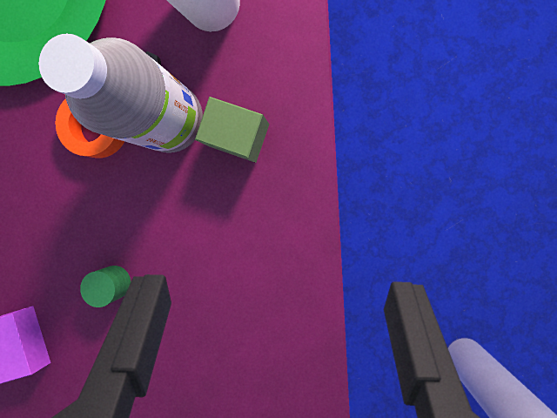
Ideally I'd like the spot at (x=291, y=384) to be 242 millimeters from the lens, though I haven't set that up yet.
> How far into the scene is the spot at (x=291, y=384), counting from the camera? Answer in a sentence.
The camera is 353 millimeters from the spot at (x=291, y=384).
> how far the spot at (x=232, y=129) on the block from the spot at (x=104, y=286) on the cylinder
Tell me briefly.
About 166 millimeters apart.
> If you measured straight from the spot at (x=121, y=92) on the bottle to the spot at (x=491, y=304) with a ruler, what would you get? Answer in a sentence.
It's about 1026 millimeters.
